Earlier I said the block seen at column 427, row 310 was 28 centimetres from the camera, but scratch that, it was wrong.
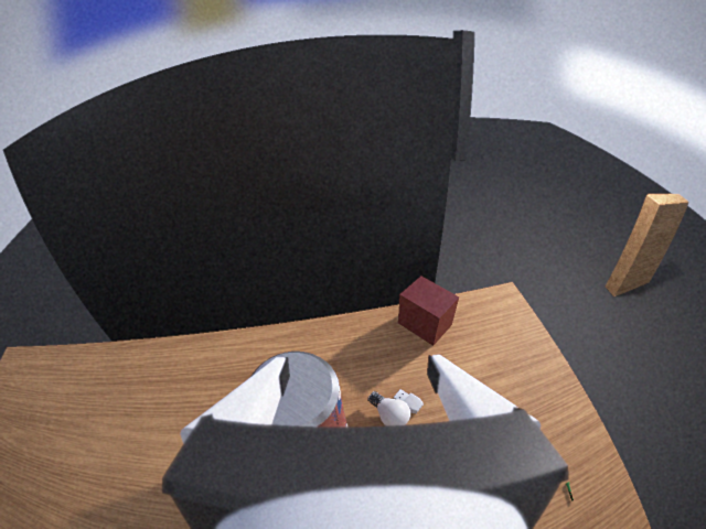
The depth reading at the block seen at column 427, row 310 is 33.3 centimetres.
